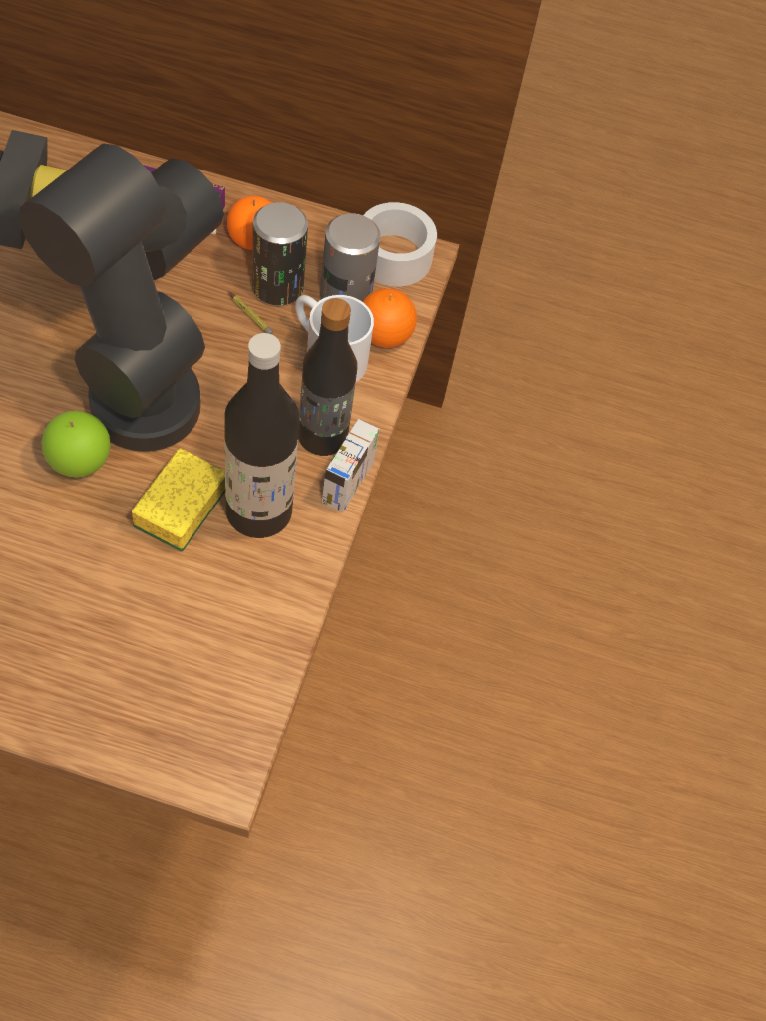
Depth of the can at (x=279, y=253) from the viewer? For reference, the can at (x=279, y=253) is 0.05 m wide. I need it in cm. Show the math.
Real size ≈ 5.0 cm (from the question)
Opposite edges: (252, 252), (305, 255)
Size in the image = √((305 − 252)² + (255 − 252)²) = 53 px
Focal length ≈ 1260 px
Depth = focal length × real size ÷ size in the image = 1260 × 5.0 ÷ 53 = 118.9 cm
